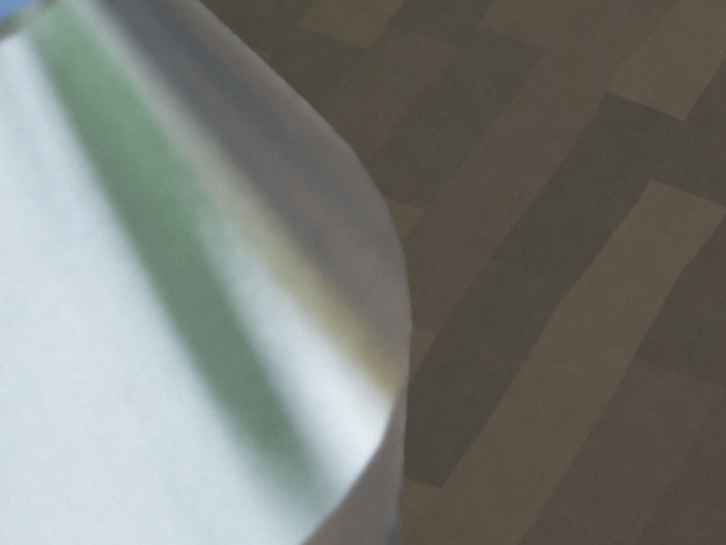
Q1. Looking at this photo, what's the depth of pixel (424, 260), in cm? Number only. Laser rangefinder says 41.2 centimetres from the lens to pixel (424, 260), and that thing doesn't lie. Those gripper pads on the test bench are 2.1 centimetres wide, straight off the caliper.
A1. 41.2

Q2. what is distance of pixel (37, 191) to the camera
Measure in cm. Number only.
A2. 16.9

